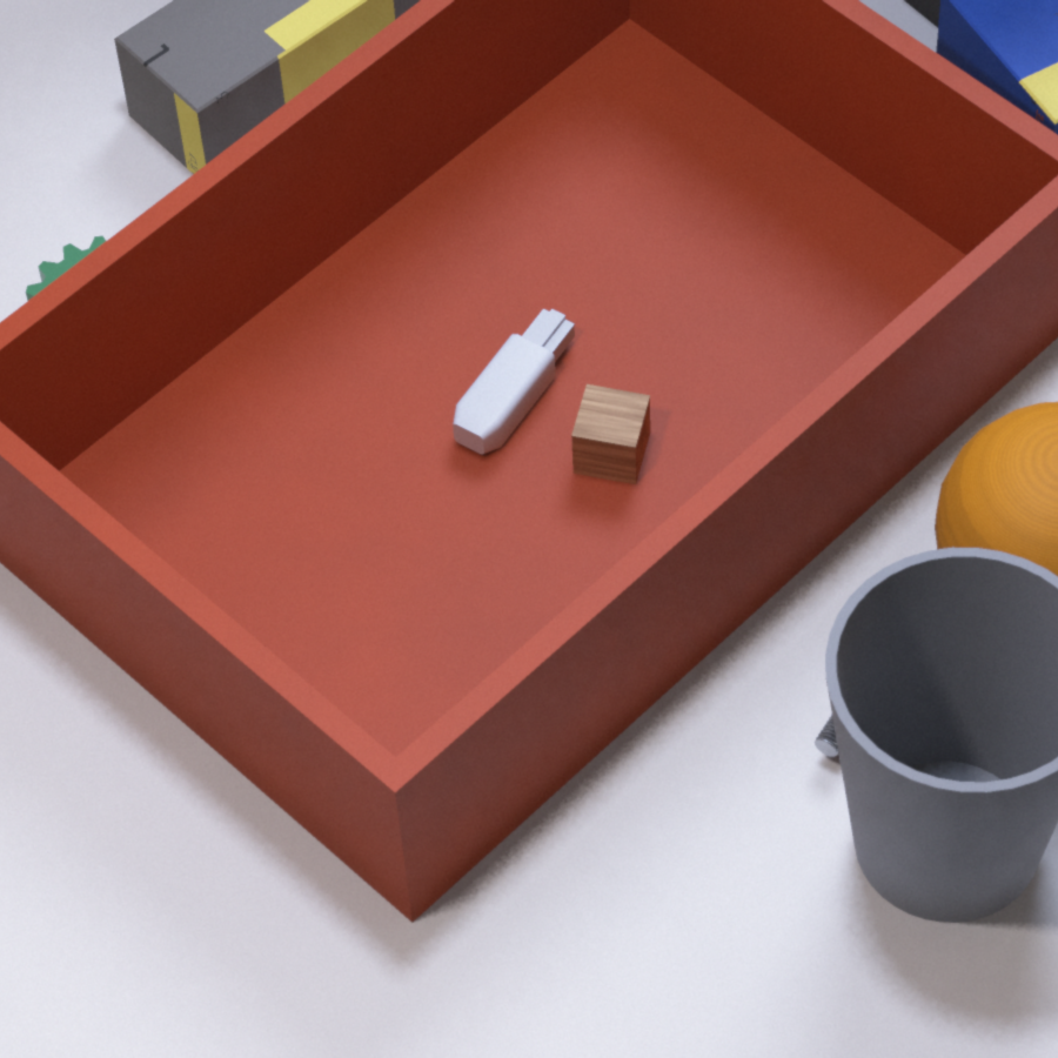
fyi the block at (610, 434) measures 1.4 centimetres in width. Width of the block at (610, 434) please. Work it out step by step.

Physical span ≈ 1.4 cm, as given
No estimate is needed, so the answer is 1.4 cm.
